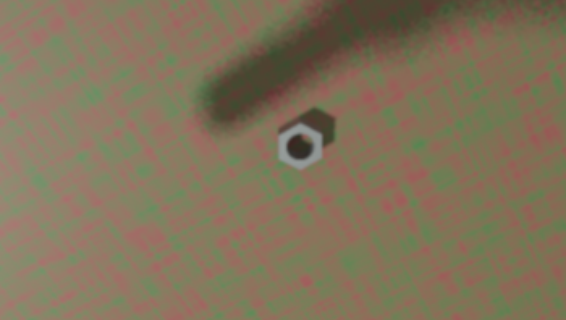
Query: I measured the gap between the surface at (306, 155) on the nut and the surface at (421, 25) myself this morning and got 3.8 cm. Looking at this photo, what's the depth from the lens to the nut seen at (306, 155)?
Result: approximately 18.1 cm
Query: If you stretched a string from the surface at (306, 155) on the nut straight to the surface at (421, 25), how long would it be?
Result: 3.8 cm
